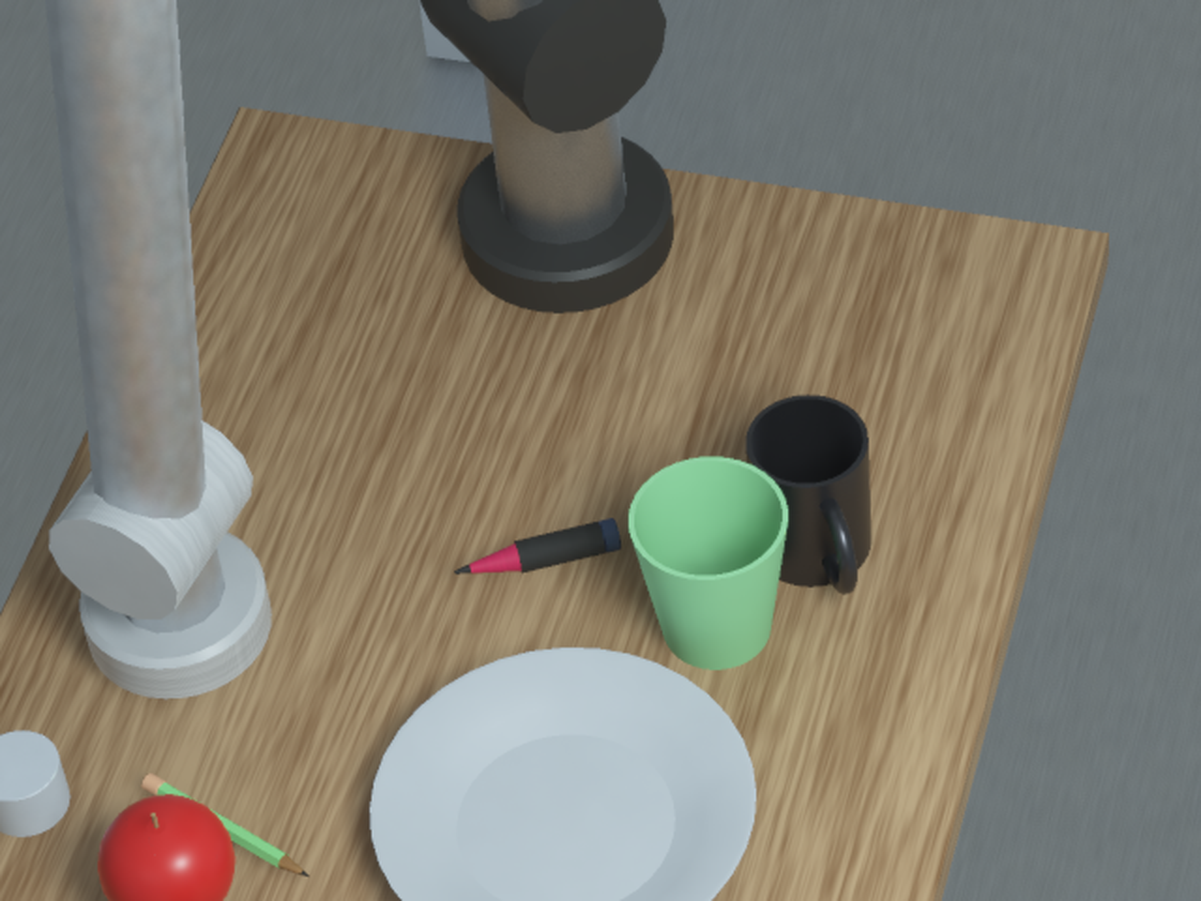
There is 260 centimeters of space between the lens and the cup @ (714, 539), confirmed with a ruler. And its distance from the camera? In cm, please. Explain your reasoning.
Depth ≈ 260.0 cm (as stated)
So the depth is 260.0 cm.
